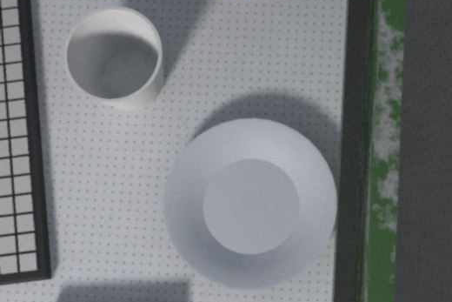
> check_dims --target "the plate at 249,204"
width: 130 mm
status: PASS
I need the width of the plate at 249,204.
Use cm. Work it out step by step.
Real size = 13.0 cm (given)
No estimate is needed, so the answer is 13.0 cm.
